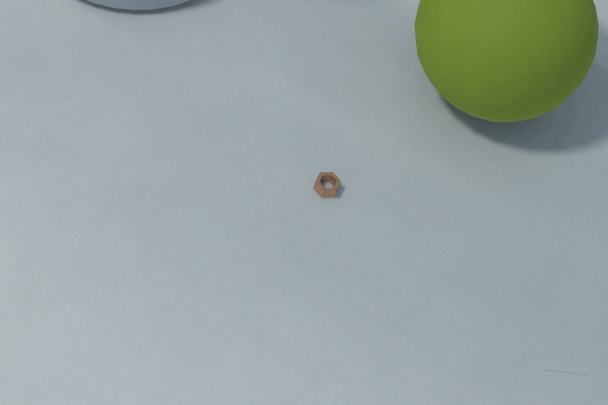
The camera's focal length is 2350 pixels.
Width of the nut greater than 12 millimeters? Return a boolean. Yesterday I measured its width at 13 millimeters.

true

